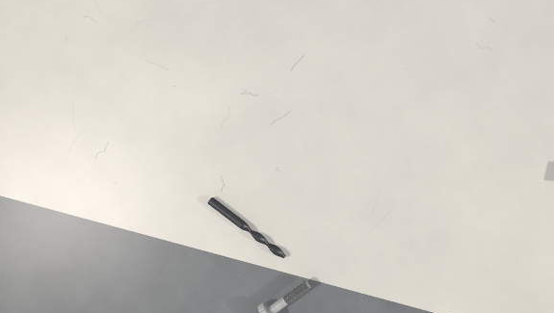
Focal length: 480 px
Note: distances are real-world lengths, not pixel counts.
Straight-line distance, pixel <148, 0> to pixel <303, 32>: 103 mm.
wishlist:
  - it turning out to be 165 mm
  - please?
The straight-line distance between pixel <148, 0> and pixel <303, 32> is 103 mm.
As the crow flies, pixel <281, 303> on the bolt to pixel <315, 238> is 46 mm.
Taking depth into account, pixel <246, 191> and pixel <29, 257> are 163 mm apart.
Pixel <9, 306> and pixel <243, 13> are 261 mm apart.
